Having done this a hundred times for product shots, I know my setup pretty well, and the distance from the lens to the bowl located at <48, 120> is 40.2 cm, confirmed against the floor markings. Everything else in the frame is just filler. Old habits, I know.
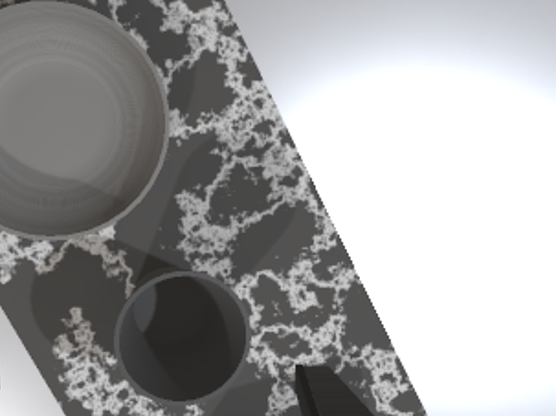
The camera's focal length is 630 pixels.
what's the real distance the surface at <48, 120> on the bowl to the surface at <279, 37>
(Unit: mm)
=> 171 millimeters
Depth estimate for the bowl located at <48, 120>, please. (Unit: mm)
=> 402 millimeters
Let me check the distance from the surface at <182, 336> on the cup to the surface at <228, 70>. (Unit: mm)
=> 191 millimeters
